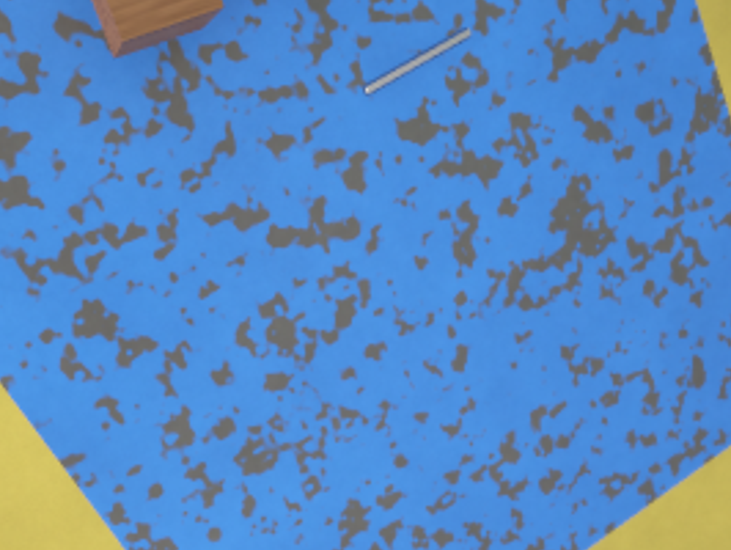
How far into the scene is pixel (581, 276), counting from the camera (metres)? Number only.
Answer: 0.307
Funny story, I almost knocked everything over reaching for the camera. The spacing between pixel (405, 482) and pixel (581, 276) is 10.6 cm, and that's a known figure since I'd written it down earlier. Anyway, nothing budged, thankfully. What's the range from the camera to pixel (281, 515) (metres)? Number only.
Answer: 0.27
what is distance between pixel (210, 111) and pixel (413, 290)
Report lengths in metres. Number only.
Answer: 0.096
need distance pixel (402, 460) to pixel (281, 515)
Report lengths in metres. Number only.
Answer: 0.052
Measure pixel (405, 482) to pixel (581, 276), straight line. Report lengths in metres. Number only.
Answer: 0.106
